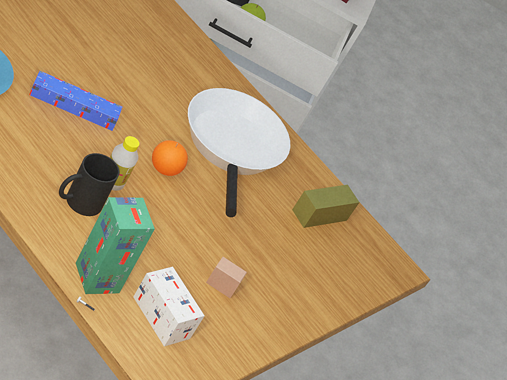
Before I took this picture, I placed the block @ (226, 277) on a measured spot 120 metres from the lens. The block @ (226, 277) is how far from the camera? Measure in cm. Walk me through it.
120 metres can't be right, so I'll go by the picture.
True size ≈ 5.4 cm
Opposite edges: (214, 269), (238, 285)
Apparent size = √((238 − 214)² + (285 − 269)²) = 29 px
Focal length ≈ 1350 px
Distance from the camera = focal length × true size / apparent size = 1350 × 5.4 / 29 = 251.4 cm
